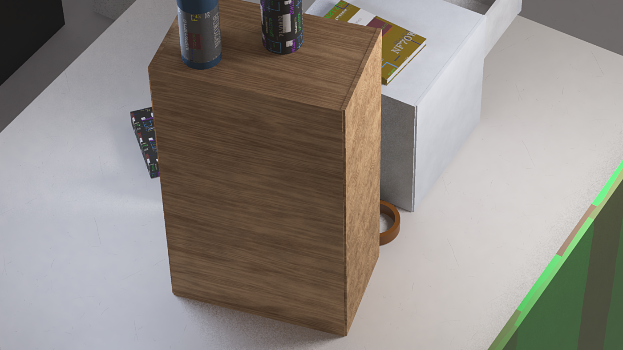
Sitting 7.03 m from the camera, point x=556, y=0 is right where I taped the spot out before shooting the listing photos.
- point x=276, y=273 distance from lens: 4.57 m
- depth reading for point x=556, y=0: 7.03 m
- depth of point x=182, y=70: 4.2 m
